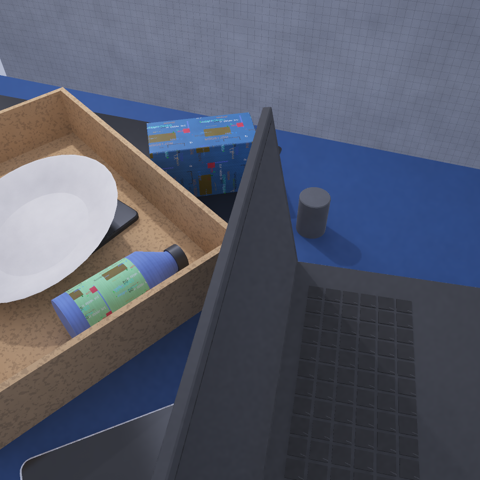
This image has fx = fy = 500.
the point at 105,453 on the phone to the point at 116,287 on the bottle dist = 15 cm
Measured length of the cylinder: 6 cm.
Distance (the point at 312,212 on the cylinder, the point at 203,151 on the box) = 15 cm
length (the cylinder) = 6 cm
